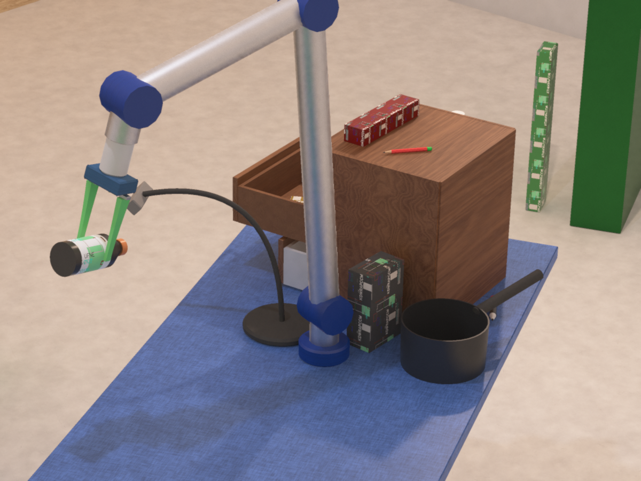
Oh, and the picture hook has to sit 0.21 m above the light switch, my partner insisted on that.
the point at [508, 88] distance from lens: 6.95 m.
